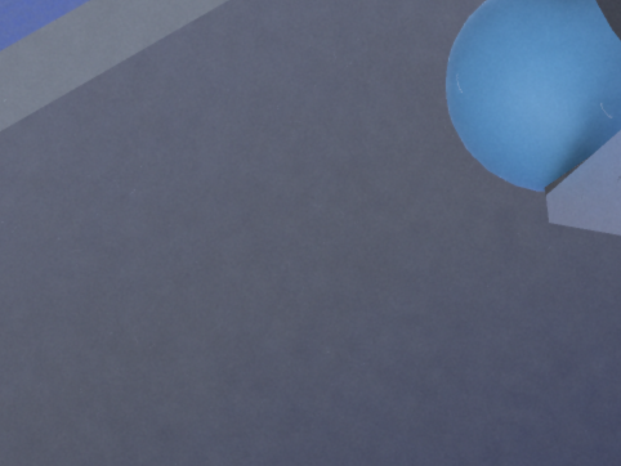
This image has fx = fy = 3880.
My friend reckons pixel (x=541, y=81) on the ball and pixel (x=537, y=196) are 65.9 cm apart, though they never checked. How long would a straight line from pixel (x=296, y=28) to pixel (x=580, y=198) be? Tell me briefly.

The 3D distance between pixel (x=296, y=28) and pixel (x=580, y=198) comes to 25.5 cm.

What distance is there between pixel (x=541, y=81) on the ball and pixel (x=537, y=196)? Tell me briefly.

Pixel (x=541, y=81) on the ball and pixel (x=537, y=196) are 36.8 cm apart.

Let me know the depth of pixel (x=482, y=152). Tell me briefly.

In camera coordinates, pixel (x=482, y=152) has a depth of 71 cm.

